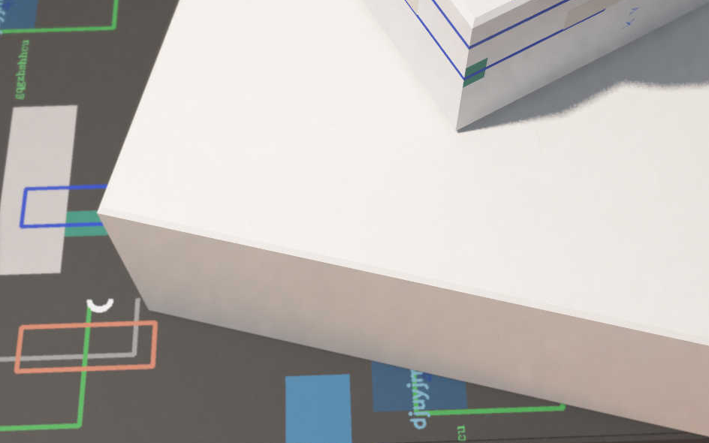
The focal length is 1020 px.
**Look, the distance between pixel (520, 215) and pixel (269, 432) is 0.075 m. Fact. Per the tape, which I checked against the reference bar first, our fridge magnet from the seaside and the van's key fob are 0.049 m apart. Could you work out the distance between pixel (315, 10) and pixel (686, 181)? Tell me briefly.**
Straight line: 0.078 m.

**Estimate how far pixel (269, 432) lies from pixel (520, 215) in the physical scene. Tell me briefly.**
It comes to 0.075 m.

